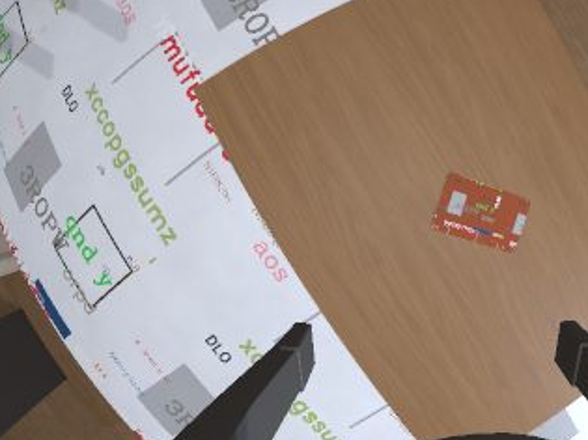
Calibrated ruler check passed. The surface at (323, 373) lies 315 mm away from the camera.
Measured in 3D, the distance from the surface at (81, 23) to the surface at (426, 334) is 425 mm.
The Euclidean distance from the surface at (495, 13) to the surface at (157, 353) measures 416 mm.
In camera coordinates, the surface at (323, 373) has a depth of 315 mm.
